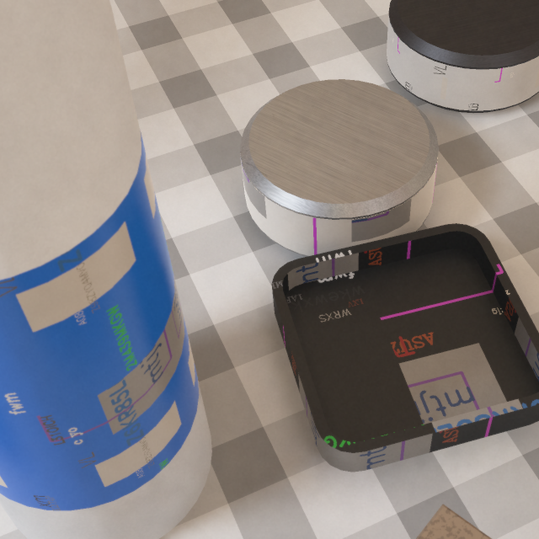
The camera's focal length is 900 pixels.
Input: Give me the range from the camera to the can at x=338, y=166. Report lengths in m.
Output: 0.373 m.
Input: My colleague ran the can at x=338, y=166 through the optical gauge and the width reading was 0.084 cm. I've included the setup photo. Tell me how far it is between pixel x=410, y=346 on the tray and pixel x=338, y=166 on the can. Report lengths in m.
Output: 0.08 m.
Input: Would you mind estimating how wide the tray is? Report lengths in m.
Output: 0.094 m.
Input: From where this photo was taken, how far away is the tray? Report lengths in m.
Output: 0.355 m.
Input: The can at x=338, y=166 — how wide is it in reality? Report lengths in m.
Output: 0.084 cm can't be right. It looks like about 0.084 m.
